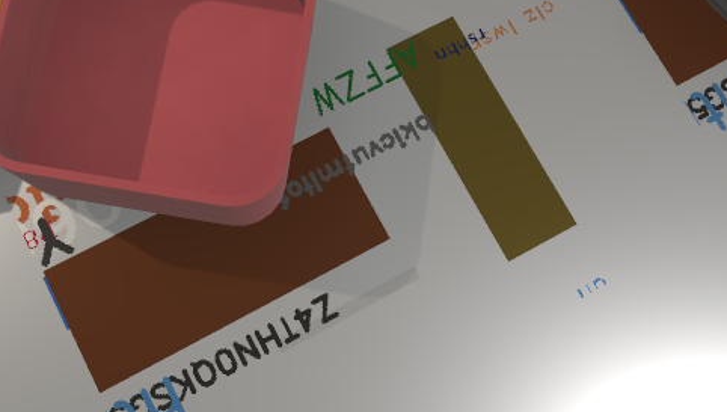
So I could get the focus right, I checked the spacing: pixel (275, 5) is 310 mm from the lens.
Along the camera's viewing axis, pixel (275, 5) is 310 mm out.
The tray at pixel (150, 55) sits 300 mm from the camera.
